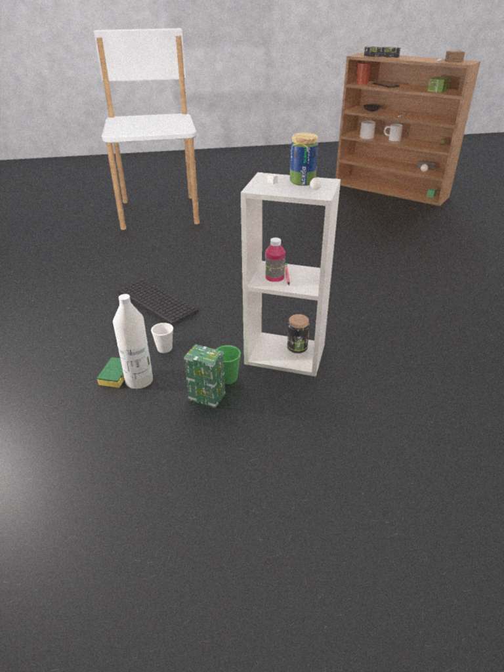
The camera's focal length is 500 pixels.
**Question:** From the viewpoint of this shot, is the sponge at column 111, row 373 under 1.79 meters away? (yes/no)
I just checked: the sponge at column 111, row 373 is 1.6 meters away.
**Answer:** yes

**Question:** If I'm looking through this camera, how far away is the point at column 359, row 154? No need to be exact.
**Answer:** about 3.13 meters

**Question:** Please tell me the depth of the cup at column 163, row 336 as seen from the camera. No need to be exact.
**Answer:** about 1.69 meters

